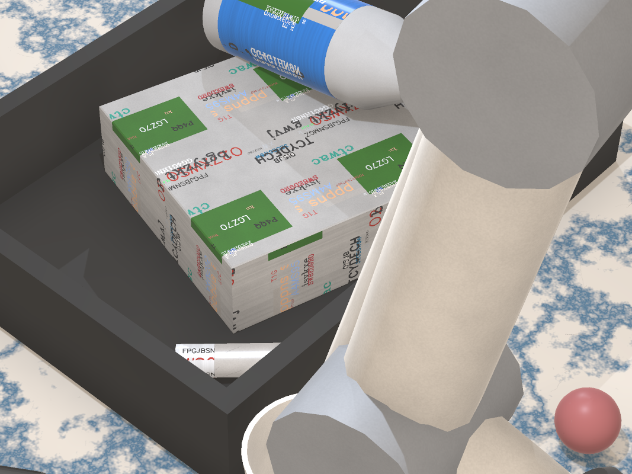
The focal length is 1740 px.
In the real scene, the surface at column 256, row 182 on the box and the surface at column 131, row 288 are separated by 10.8 cm, point to point.
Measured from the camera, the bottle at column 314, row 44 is 114.6 cm away.
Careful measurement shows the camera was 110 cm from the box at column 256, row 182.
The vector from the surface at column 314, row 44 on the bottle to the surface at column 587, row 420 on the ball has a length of 30.6 cm.
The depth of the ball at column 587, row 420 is 100 cm.
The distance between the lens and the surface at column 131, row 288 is 111.3 cm.
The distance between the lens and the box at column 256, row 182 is 110 cm.
